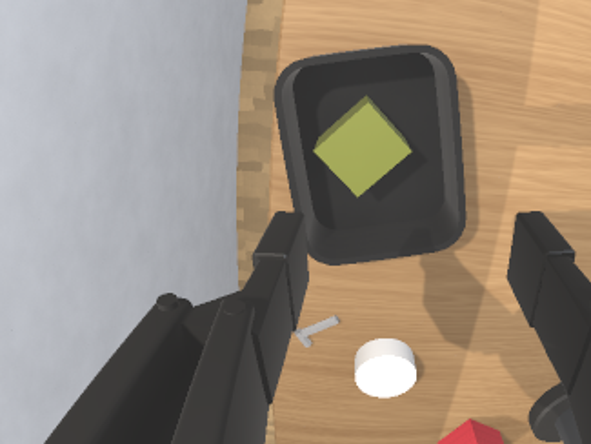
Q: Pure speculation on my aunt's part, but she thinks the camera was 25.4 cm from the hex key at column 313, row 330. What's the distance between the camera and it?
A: 33.1 cm
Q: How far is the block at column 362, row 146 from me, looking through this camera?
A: 23.5 cm
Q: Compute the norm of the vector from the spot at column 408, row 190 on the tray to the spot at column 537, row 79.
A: 11.9 cm
